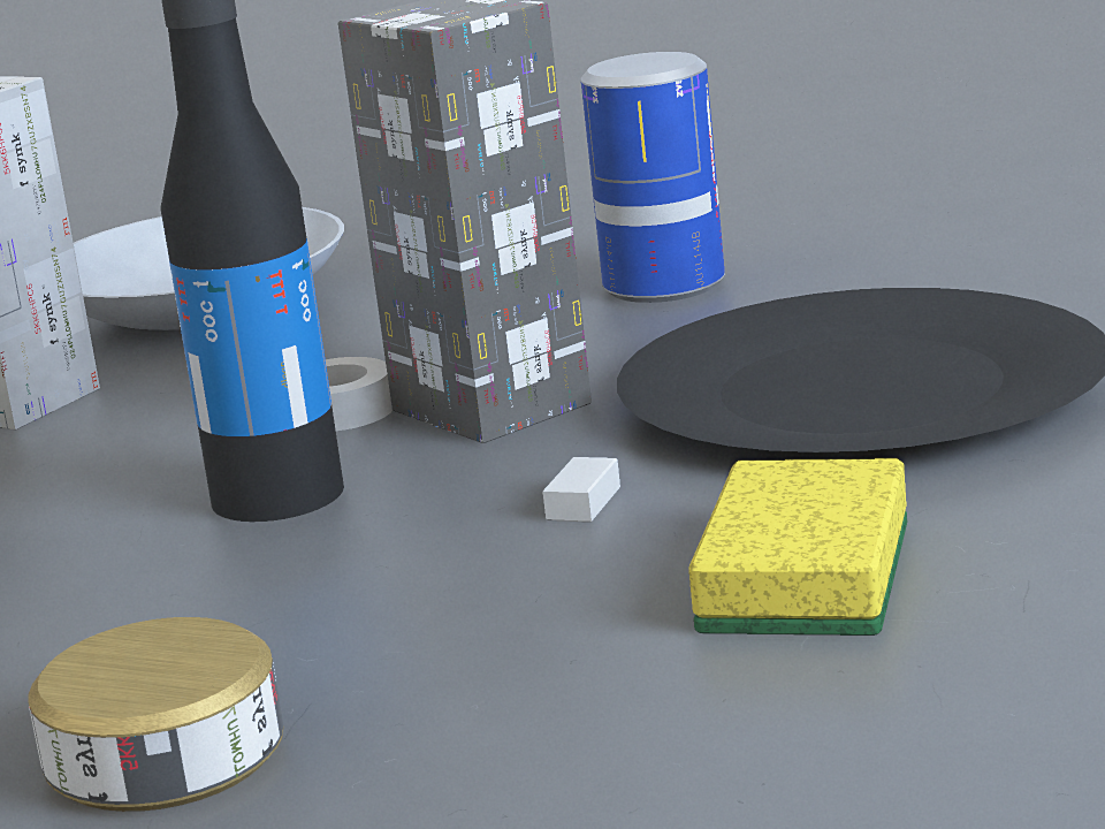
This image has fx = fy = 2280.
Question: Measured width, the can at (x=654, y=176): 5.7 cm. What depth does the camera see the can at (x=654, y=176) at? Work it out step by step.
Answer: Real size ≈ 5.7 cm (given)
Edge pixels: (592, 182), (714, 172)
Size in pixels = √((714 - 592)² + (182 - 172)²) = 122 px
Depth = focal length · real size / size in pixels = 2280 · 5.7 / 122 = 106.5 cm
